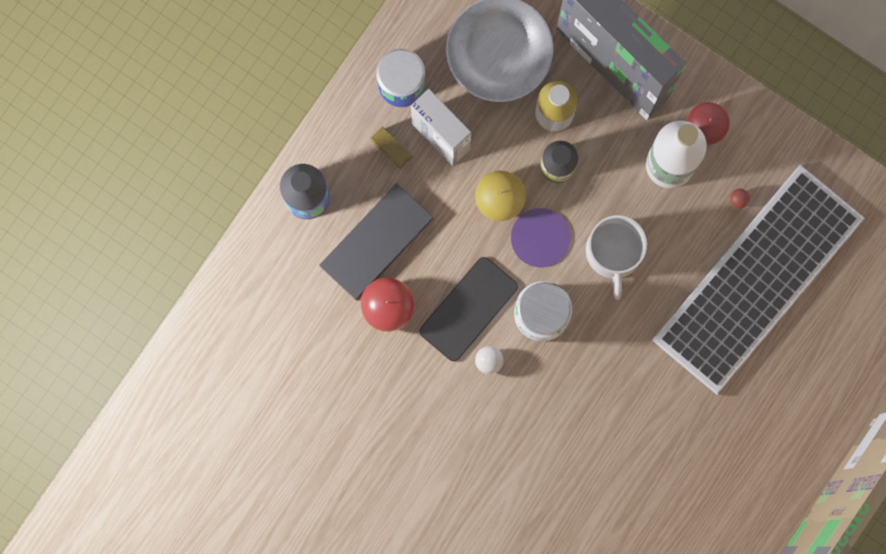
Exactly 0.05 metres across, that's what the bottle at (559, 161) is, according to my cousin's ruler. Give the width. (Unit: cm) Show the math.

Real size = 5.0 cm (given)
Answer: 5.0 cm
